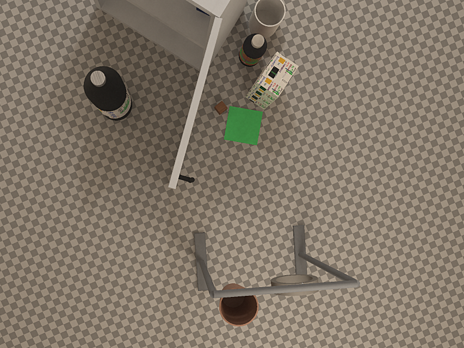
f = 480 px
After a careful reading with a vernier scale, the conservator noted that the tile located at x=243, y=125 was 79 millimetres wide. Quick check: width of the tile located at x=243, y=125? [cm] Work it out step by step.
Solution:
True size ≈ 7.9 cm (from the question)
So the width is 7.9 cm.
